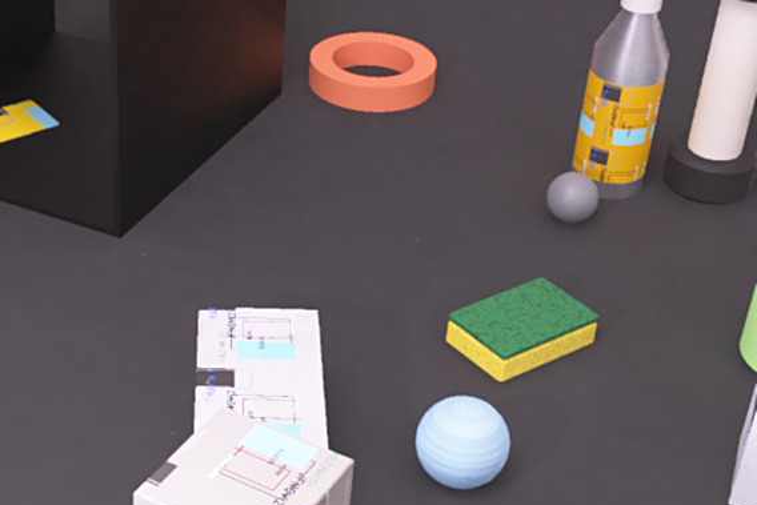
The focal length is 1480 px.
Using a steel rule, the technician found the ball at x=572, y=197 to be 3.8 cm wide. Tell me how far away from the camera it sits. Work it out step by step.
Physical size = 3.8 cm (given)
Edge pixels: (547, 197), (597, 197)
Apparent size = 597 - 547 = 50 px
Distance from the camera = focal length * physical size / apparent size = 1480 * 3.8 / 50 = 112.5 cm
